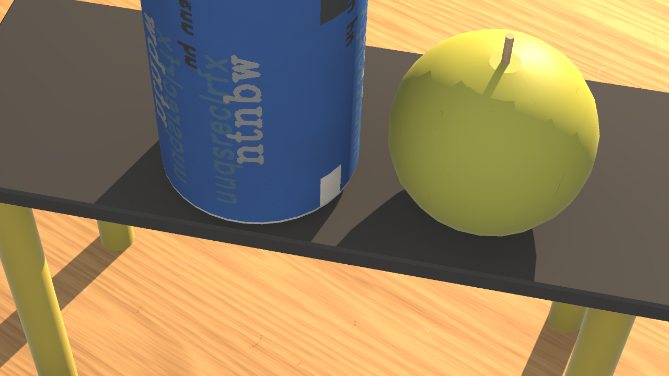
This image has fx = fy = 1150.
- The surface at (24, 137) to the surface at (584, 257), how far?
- About 19.1 cm.
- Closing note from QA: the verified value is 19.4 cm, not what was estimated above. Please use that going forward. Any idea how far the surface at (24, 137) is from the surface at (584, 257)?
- 19.4 cm
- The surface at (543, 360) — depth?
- It's 50.7 cm away.
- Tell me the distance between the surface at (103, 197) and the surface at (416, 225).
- 10.4 cm
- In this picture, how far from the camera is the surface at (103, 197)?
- That's 38.2 cm.
